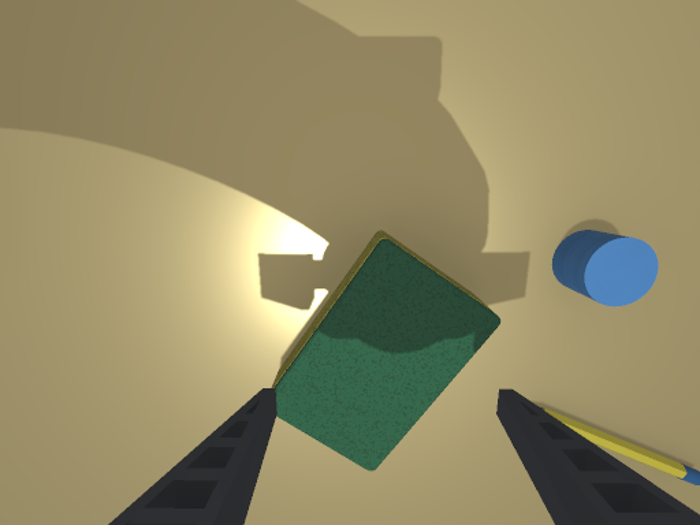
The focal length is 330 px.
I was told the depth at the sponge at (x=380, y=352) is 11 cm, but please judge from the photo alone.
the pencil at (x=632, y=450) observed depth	18 cm.
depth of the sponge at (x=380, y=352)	15 cm.
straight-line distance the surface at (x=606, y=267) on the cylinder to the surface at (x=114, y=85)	24 cm.
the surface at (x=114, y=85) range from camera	15 cm.
